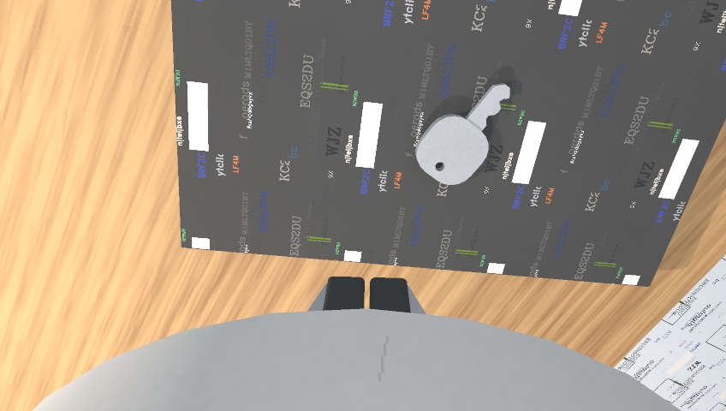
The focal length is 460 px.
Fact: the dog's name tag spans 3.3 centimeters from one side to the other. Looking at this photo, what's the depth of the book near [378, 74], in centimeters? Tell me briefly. It's 17.9 centimeters away.
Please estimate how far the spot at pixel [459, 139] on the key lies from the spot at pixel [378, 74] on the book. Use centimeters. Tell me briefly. Roughly 4.2 centimeters in a straight line.
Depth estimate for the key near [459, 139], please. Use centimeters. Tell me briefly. I'd estimate 18.8 centimeters.
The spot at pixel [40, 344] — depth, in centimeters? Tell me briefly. Depth: 24.4 centimeters.
